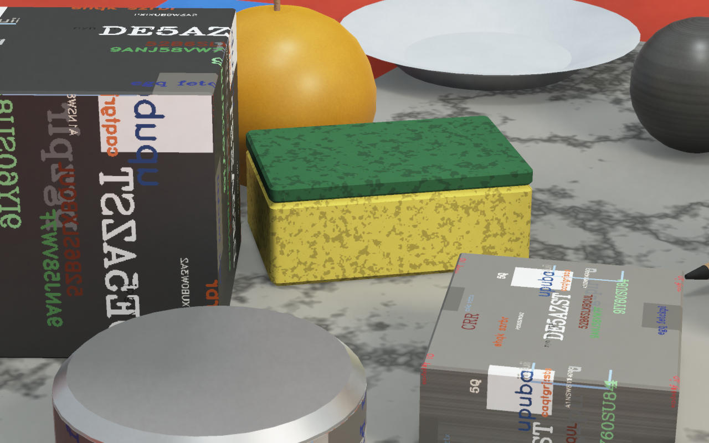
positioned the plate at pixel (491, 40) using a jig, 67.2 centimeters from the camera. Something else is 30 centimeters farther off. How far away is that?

97.2 centimeters

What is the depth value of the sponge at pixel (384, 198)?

approx. 46.1 centimeters

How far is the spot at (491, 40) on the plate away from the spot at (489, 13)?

approx. 2.2 centimeters

